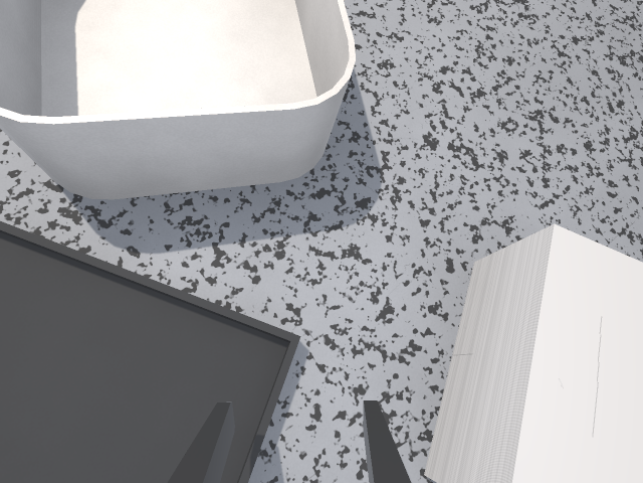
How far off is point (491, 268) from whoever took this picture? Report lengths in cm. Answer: 15.8 cm
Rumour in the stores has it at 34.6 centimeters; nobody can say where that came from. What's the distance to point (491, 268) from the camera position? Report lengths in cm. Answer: 15.8 cm
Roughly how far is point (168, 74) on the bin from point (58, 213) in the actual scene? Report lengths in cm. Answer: 7.4 cm
